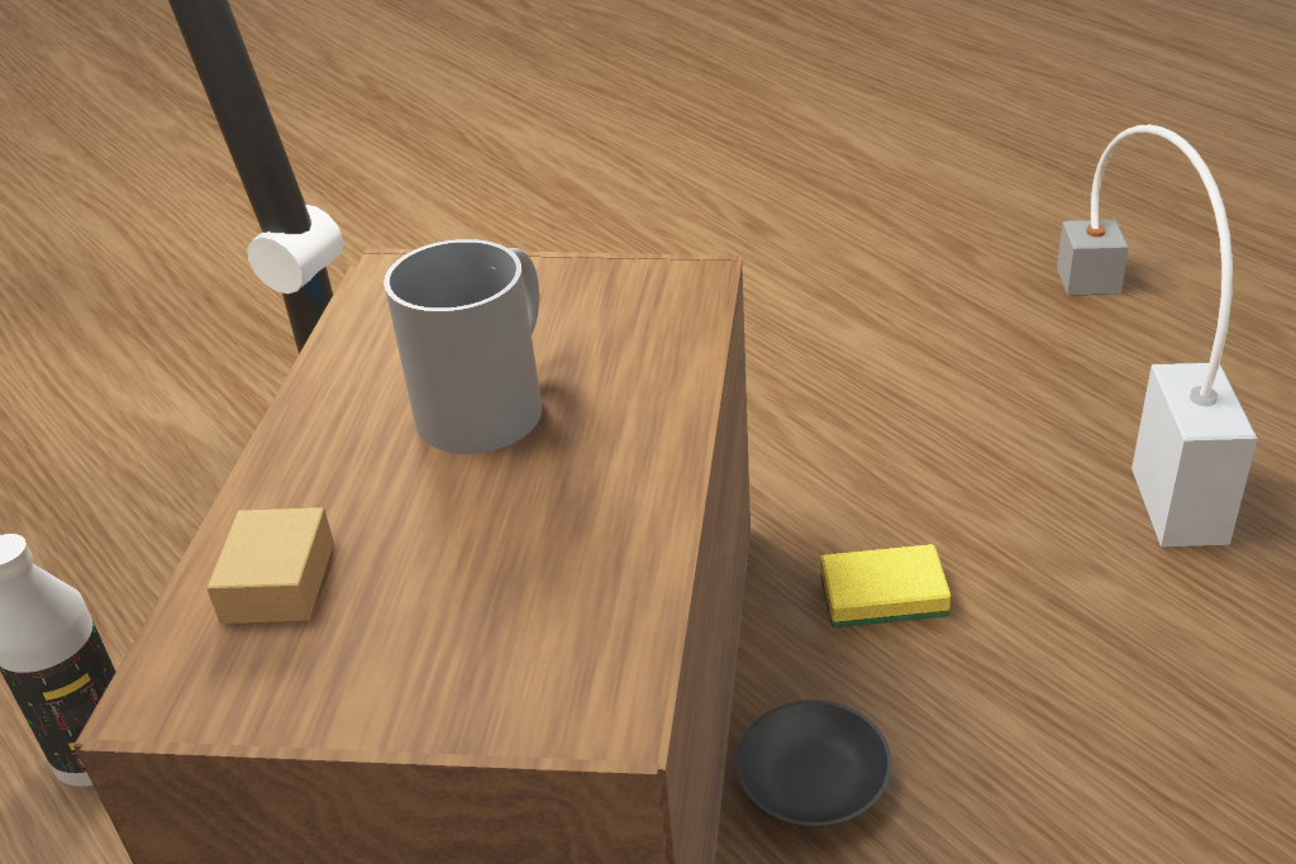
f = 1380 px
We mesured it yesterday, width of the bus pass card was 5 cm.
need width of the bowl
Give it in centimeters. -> approximately 11 cm
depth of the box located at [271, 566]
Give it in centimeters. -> approximately 72 cm
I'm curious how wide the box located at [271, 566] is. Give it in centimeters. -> approximately 6 cm
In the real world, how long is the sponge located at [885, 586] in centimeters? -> approximately 10 cm
